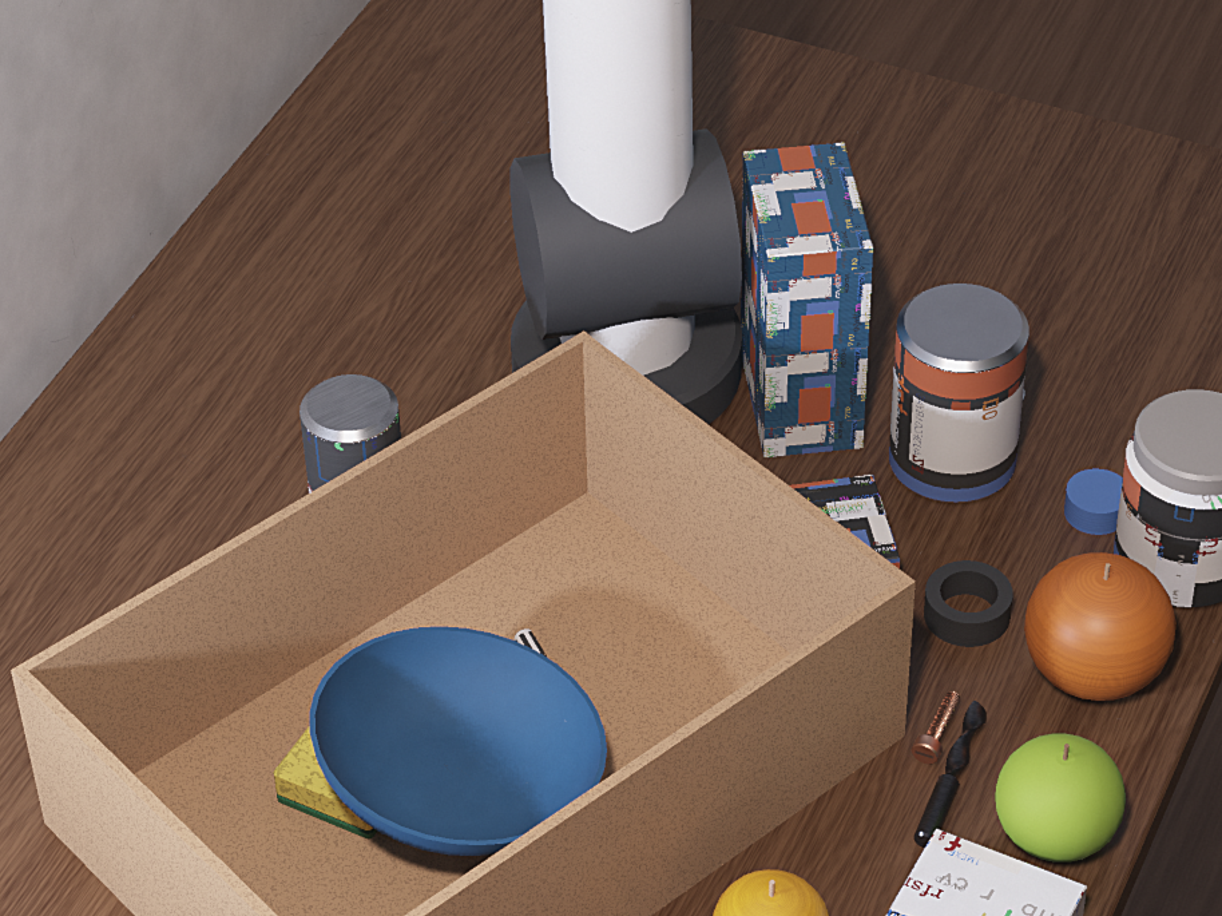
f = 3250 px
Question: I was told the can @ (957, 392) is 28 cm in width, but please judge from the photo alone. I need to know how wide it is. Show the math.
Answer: Distance from the camera ~ 182.9 cm
Endpoints: (894, 389), (1022, 396)
Span in pixels = sqrt((1022 - 894)**2 + (396 - 389)**2) = 128 px
True span = distance from the camera * span in pixels / focal length = 182.9 * 128 / 3250 = 7.2 cm
